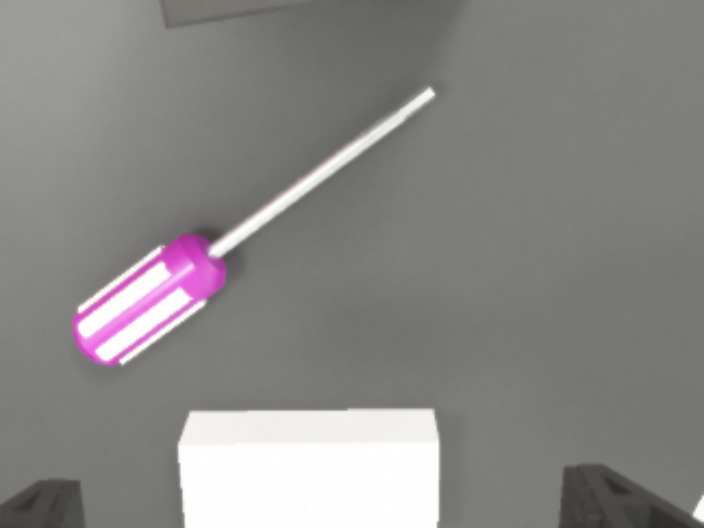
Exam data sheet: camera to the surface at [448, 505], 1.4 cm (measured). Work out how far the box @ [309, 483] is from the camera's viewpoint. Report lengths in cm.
Looks like 25.4 cm.

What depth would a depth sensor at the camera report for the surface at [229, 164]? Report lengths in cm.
Estimated at 24.7 cm.

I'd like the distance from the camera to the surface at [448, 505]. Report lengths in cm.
Roughly 28.2 cm. The 1.4 cm figure must have the wrong number or unit.

